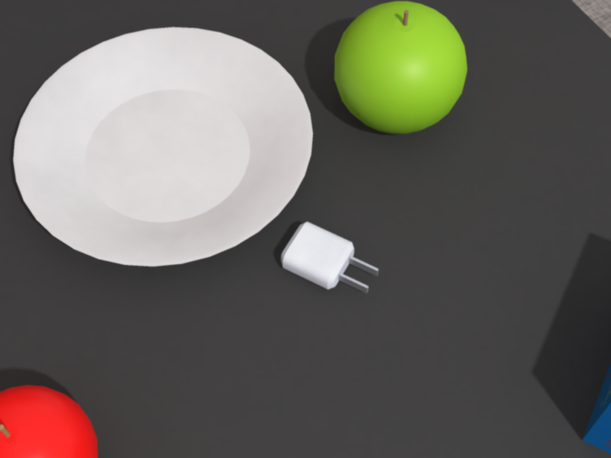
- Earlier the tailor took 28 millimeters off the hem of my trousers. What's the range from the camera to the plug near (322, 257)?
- 514 millimeters.
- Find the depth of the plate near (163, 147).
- 572 millimeters.
